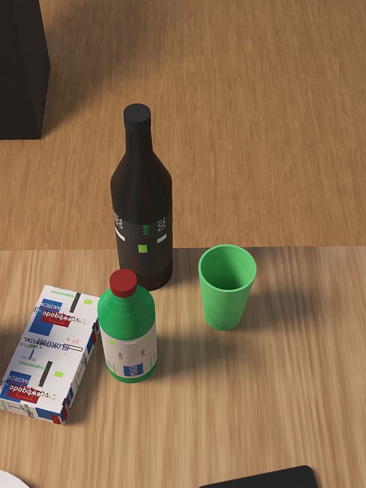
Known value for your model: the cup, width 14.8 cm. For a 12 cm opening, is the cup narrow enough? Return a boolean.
false
